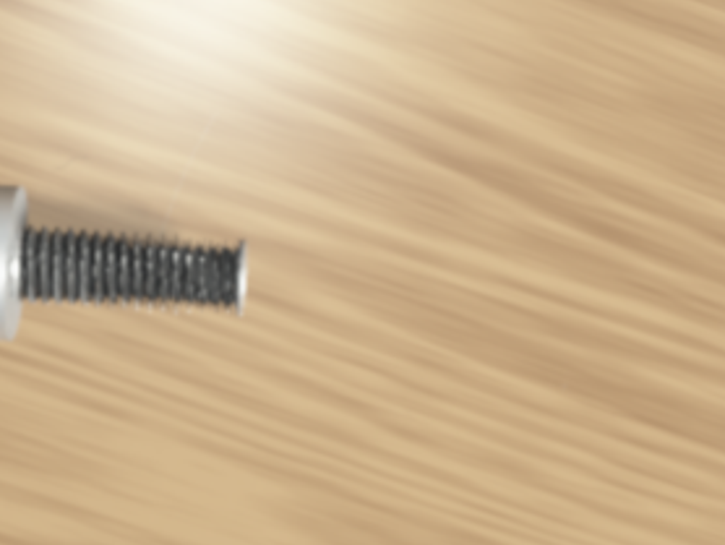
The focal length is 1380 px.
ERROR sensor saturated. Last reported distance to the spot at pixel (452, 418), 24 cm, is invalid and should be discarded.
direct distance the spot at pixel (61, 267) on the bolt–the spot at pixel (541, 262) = 10 cm
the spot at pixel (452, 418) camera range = 30 cm
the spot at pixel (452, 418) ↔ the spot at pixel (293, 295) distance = 4.4 cm
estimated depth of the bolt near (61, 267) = 26.3 cm
